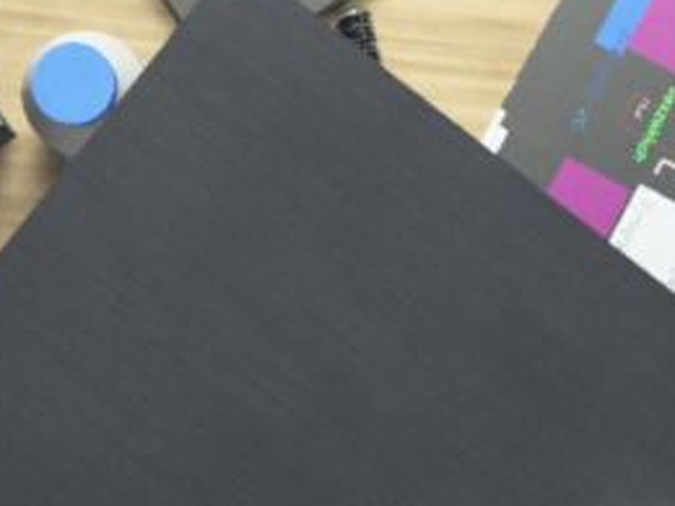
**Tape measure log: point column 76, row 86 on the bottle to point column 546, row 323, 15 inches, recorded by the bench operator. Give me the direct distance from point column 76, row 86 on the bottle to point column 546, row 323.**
15 inches

